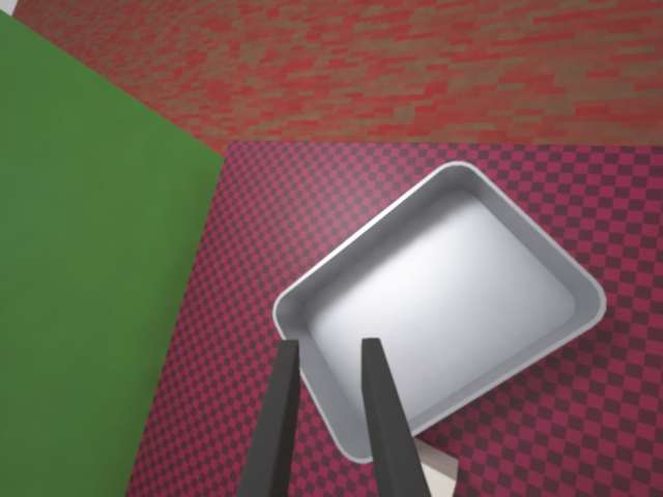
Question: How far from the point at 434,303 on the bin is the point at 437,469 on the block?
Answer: ~0.168 m

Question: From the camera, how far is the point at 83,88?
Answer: ~0.468 m

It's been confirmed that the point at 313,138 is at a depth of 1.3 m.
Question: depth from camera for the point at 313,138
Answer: 1.3 m

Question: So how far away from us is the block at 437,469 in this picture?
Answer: ~0.306 m

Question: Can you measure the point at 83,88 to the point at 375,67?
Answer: ~1.07 m

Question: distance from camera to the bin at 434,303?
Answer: ~0.38 m

